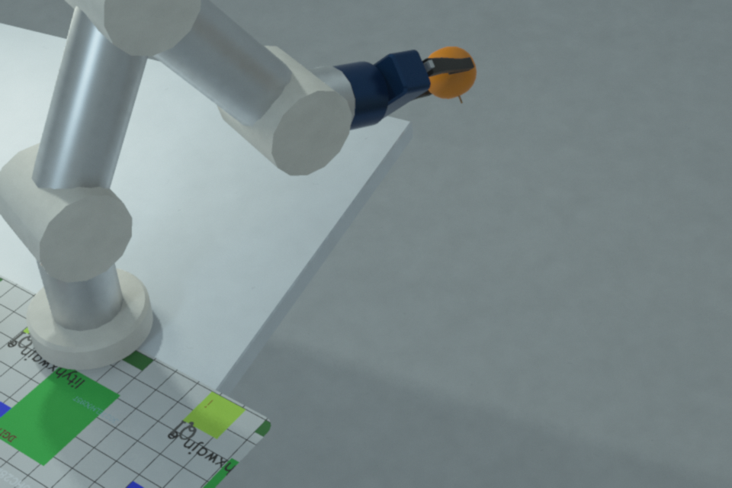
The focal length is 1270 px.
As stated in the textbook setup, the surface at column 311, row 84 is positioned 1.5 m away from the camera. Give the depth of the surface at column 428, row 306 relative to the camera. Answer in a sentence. The depth is 2.9 m.
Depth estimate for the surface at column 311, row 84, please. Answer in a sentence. The stated value is 1.5 m.
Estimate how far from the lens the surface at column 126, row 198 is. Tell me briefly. Depth: 1.8 m.
